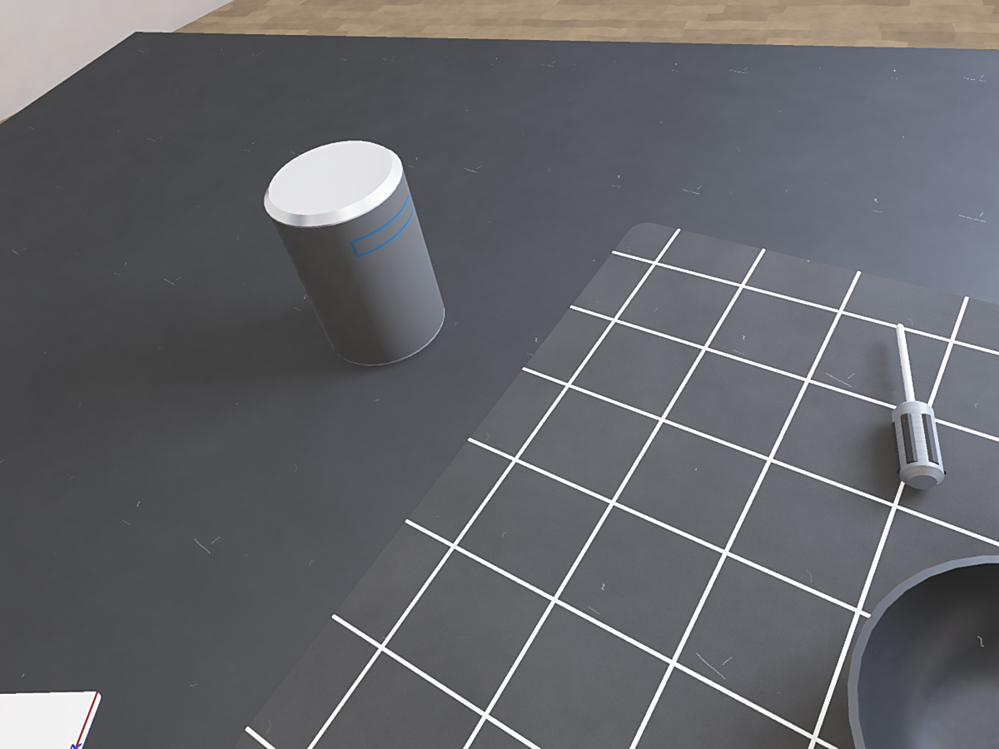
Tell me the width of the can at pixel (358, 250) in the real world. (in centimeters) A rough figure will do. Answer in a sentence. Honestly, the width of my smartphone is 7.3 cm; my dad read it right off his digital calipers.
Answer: The width across the can at pixel (358, 250) works out to 7 cm.
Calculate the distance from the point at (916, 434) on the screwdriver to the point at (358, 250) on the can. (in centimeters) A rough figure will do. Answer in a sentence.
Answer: Going straight from the point at (916, 434) on the screwdriver to the point at (358, 250) on the can covers 28 cm.
